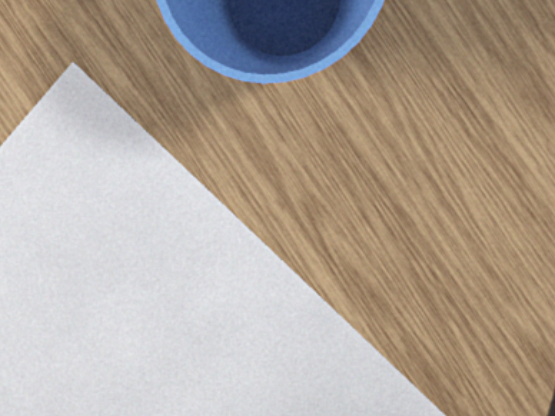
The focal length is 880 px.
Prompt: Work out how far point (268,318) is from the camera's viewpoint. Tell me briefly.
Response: Close to 440 millimeters.

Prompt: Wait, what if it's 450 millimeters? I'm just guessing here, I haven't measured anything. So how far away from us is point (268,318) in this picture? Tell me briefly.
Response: I'd estimate 440 millimeters.

